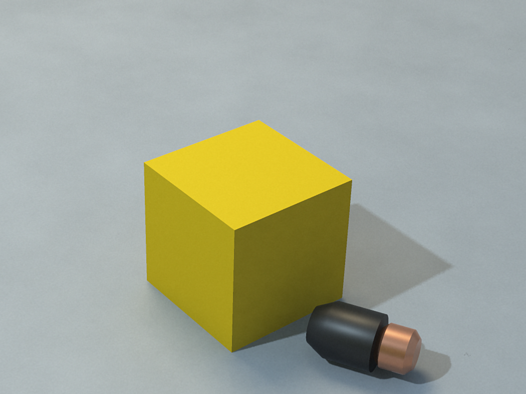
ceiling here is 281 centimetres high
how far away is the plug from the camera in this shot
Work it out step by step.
Actual size ≈ 2.1 cm
Edge pixels: (355, 367), (372, 309)
Size in the image = √((372 − 355)² + (367 − 309)²) = 60 px
Focal length ≈ 1210 px
Depth = focal length × actual size / size in the image = 1210 × 2.1 / 60 = 42.4 cm
